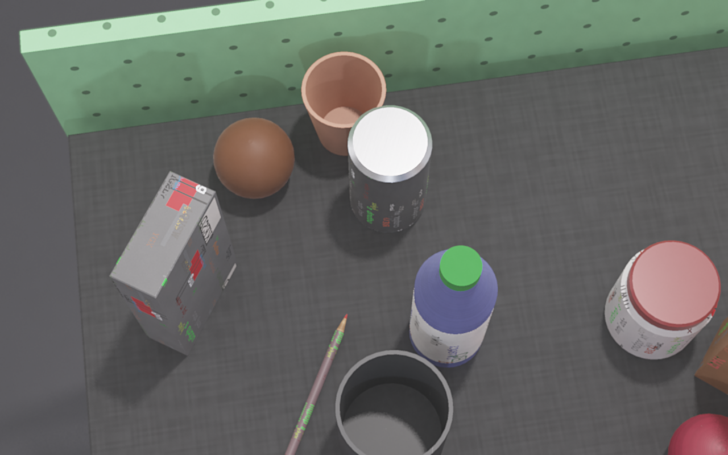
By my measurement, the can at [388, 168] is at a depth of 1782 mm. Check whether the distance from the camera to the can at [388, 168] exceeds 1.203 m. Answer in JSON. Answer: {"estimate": true}
